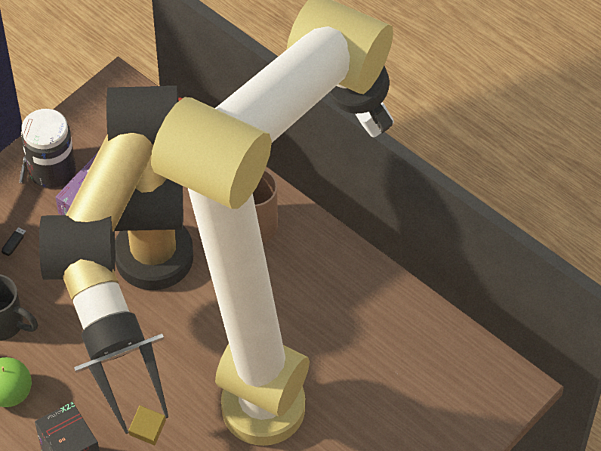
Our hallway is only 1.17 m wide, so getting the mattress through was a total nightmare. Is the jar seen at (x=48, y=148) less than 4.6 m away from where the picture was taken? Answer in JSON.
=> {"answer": true}
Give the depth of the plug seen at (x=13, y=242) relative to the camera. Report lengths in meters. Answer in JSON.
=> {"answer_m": 2.93}
